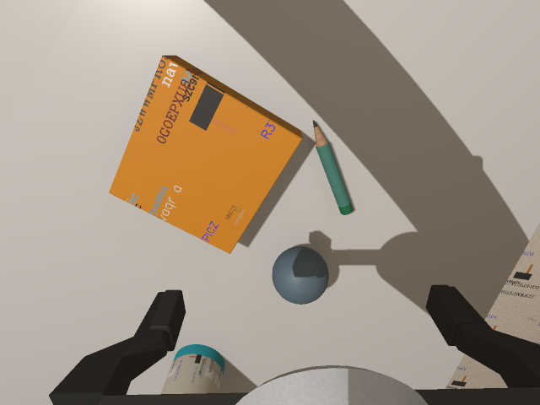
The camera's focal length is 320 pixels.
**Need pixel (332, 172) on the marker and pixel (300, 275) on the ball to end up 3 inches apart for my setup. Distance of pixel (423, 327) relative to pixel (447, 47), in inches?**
11.8

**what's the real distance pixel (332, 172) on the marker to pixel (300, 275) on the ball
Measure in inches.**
3.9

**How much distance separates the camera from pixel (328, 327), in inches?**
15.2

